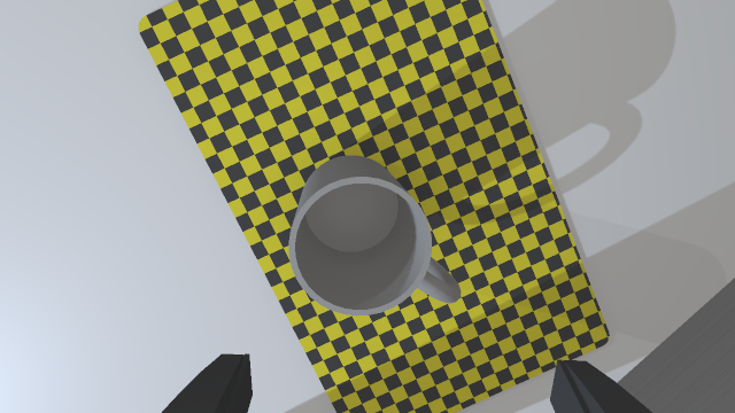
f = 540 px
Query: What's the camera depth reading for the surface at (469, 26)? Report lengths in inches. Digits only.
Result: 13.4
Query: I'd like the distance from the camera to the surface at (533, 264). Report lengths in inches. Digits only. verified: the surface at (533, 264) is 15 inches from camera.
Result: 15
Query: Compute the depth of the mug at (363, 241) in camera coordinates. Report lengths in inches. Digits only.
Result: 14.4
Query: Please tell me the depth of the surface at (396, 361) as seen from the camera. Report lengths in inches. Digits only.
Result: 15.3
